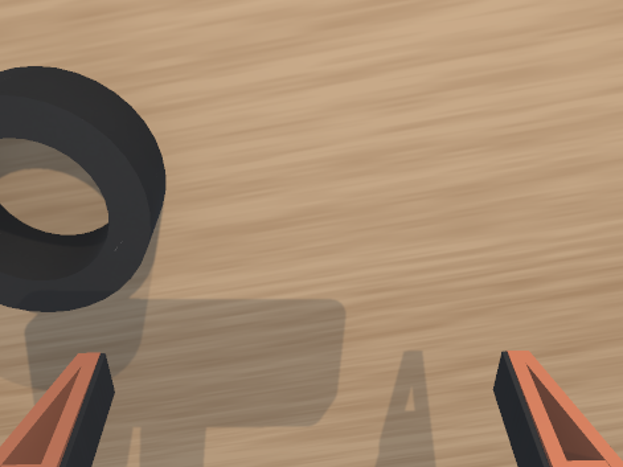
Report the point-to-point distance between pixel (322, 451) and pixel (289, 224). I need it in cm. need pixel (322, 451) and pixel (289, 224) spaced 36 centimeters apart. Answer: 7.8 centimeters.
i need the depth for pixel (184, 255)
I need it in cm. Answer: 15.4 centimeters.
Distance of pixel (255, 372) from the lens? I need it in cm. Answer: 17.4 centimeters.
